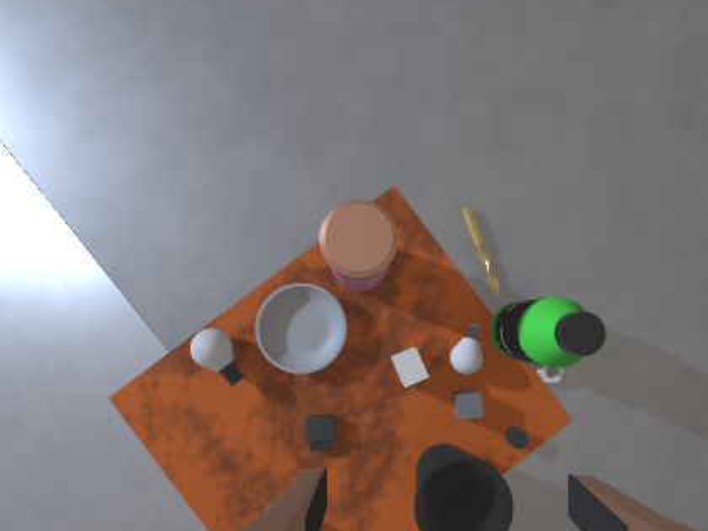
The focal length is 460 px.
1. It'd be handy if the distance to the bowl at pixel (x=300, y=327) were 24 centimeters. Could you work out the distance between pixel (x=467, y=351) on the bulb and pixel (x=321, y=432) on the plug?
Roughly 15.2 centimeters in a straight line.
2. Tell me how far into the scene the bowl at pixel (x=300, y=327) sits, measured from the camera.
Its depth is about 43 centimeters.
